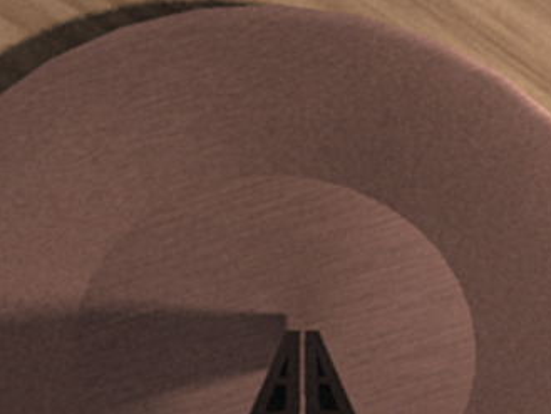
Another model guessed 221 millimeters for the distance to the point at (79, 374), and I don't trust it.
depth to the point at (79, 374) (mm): 184
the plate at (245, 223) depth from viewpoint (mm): 167
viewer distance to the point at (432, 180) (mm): 156
